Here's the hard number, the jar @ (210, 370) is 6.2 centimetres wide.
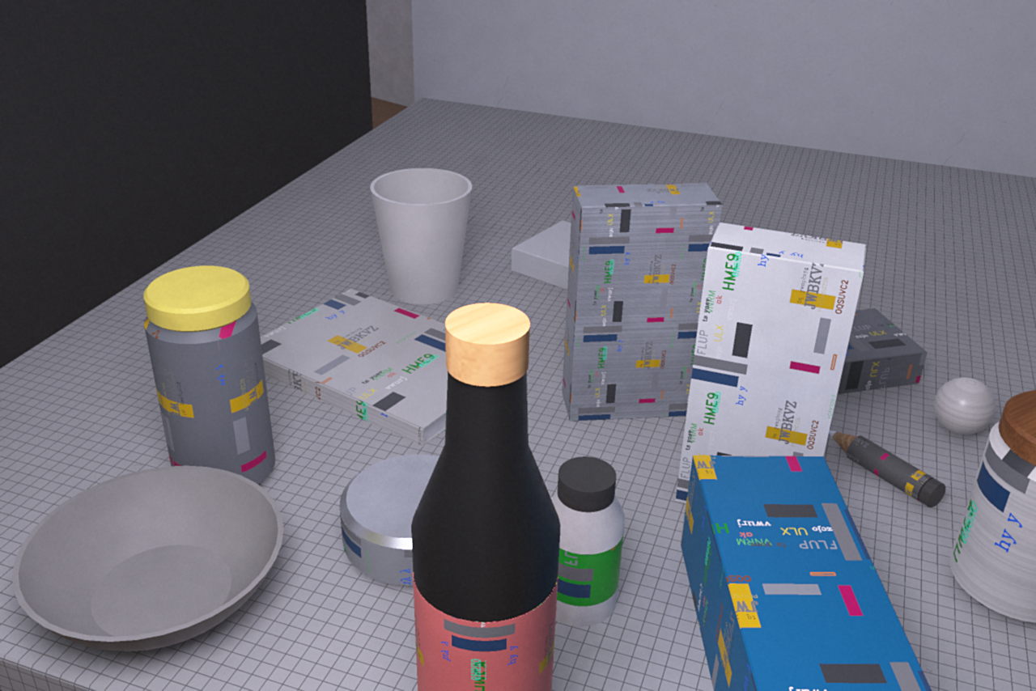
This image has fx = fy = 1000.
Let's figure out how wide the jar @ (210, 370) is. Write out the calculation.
Physical span = 6.2 cm, as given
So the width is 6.2 cm.
